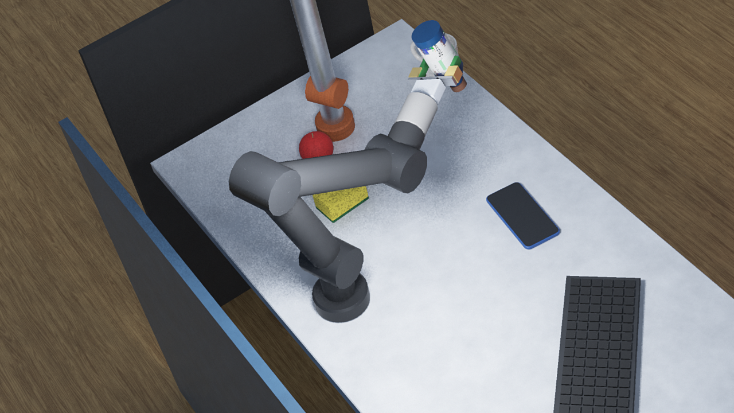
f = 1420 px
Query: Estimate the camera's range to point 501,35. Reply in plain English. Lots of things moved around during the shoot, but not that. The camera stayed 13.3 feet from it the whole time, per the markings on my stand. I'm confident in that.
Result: The answer is 13.3 feet.
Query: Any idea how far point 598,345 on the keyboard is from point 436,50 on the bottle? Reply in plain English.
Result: 1.9 feet
